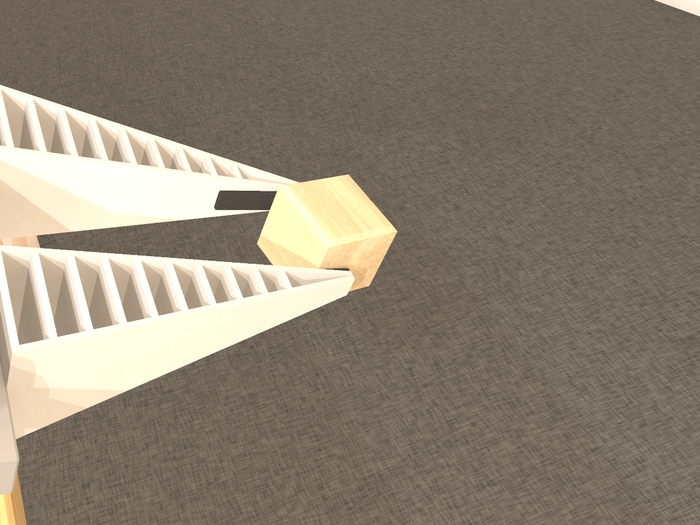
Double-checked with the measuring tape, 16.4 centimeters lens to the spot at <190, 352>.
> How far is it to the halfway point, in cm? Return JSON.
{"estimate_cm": 8.2}
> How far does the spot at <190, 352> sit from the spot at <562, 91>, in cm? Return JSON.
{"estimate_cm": 129.9}
